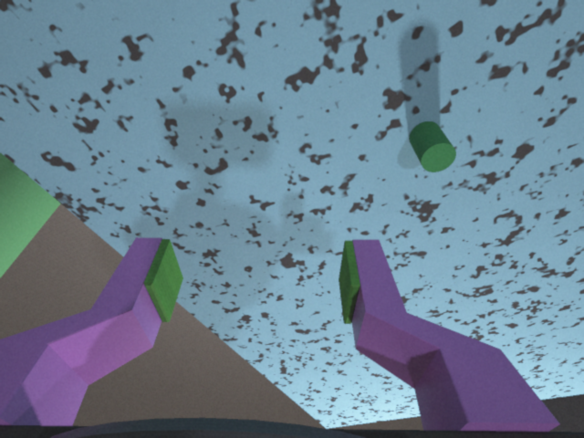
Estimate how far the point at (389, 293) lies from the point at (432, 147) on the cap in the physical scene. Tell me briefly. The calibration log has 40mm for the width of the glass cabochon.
Approximately 95mm.

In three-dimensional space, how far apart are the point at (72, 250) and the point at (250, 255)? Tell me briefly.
Approximately 1423mm.

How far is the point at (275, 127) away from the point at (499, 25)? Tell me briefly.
Straight line: 103mm.

